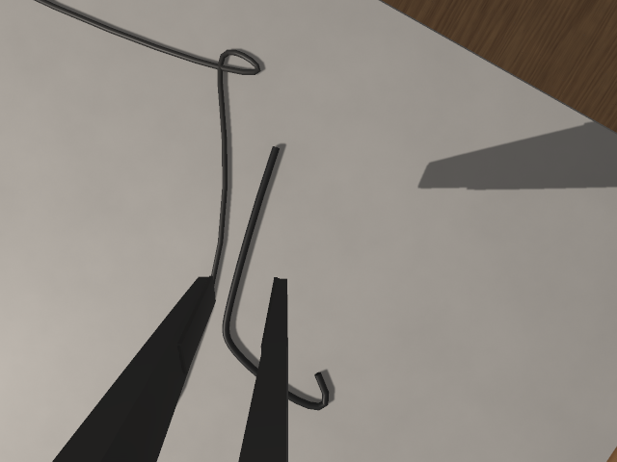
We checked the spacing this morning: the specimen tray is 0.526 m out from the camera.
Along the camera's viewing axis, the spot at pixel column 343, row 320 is 0.271 m out.
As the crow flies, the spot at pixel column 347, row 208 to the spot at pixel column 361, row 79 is 0.089 m.
